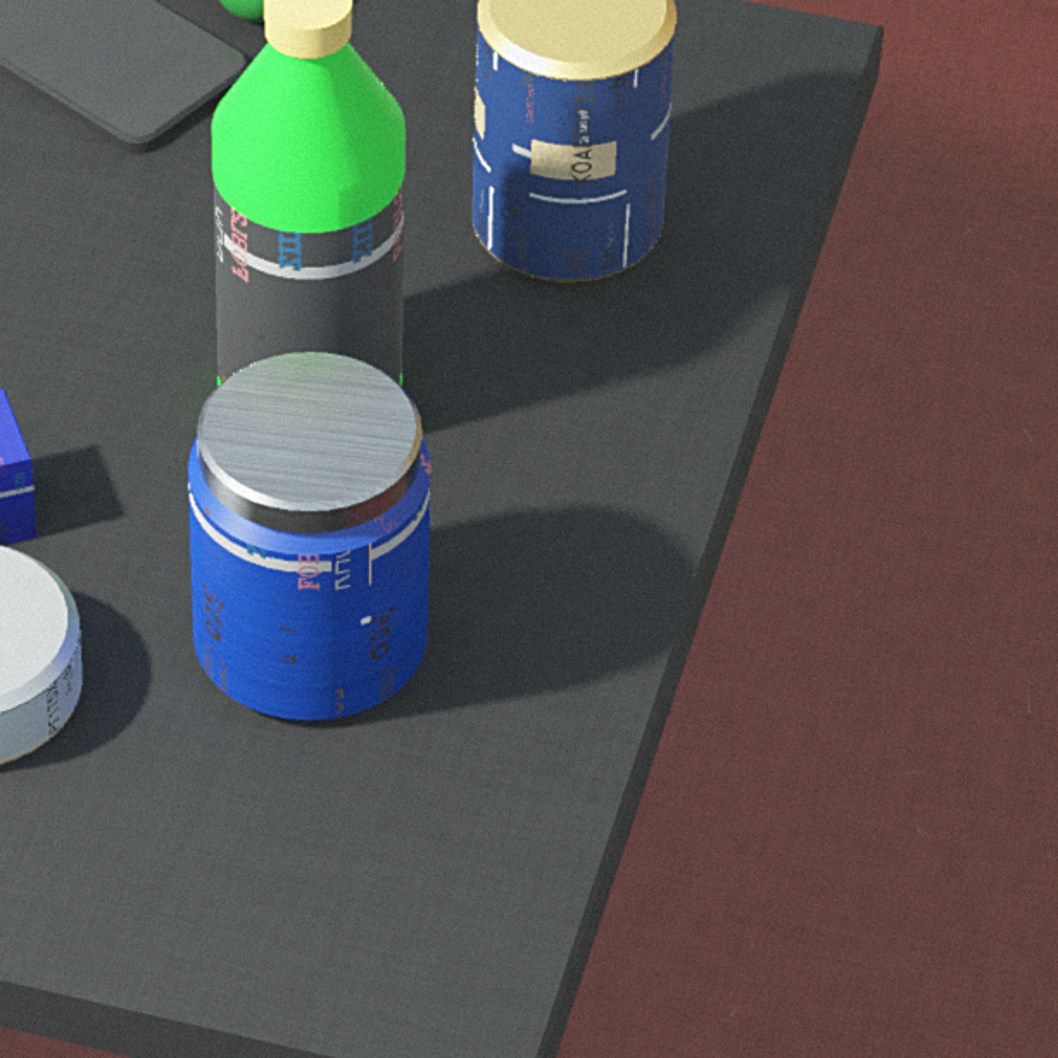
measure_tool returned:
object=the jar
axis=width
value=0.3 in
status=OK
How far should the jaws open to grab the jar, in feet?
It looks closer to 0.3 feet, so I'd double-check that 0.3 in.
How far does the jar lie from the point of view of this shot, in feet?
approximately 5.4 feet
